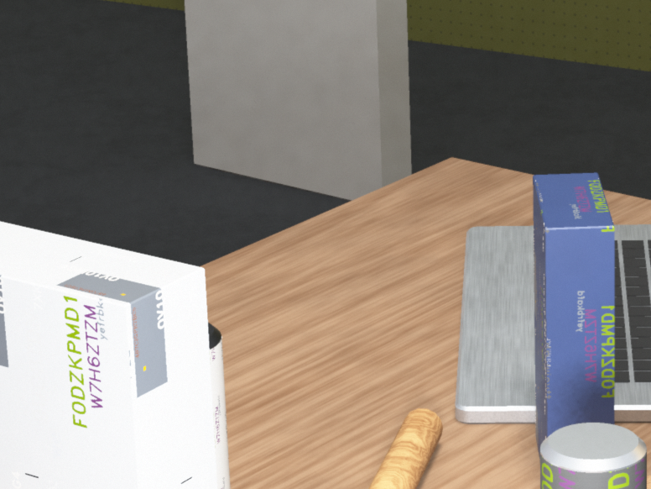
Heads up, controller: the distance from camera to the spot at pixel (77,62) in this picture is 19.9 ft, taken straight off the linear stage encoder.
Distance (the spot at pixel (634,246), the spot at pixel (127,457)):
2.9 ft
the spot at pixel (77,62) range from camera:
19.9 ft
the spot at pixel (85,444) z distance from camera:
5.4 ft
